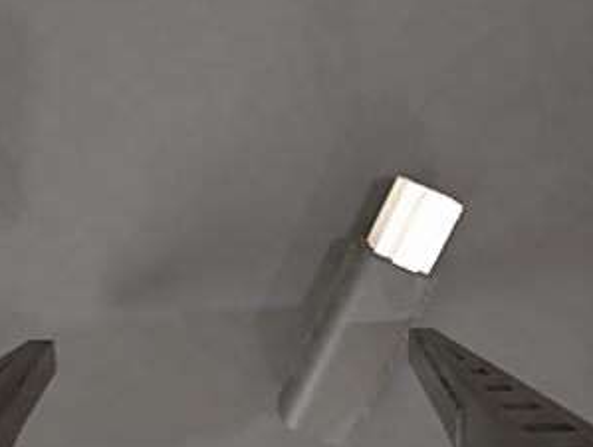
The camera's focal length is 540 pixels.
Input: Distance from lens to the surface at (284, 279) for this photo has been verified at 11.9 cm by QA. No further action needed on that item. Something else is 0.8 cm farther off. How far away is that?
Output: 12.7 cm
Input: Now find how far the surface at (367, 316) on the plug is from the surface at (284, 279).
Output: 2 cm
